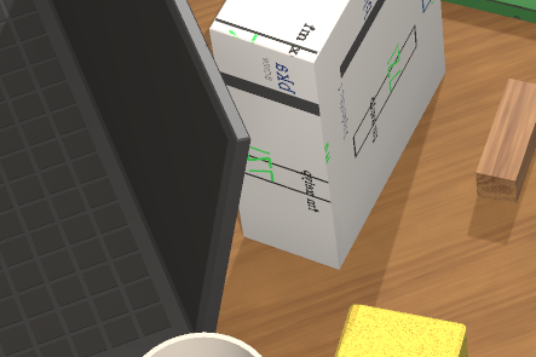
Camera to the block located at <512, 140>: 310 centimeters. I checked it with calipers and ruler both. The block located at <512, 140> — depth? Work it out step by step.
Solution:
Distance from the camera = 310.0 cm (as stated)
There's nothing to calculate: the depth is 310.0 cm.
